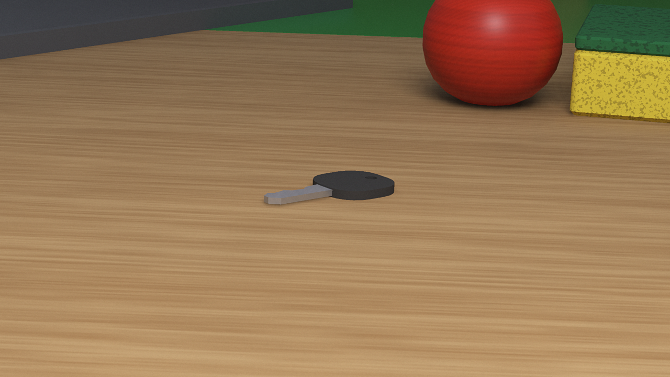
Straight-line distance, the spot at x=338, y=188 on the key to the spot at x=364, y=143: 7.9 centimetres.
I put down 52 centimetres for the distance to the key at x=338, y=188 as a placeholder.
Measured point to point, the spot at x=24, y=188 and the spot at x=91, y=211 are 3.6 centimetres apart.
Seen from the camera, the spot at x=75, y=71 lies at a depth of 67.5 centimetres.
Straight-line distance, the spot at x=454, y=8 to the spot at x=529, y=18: 3.1 centimetres.
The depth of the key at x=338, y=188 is 47.8 centimetres.
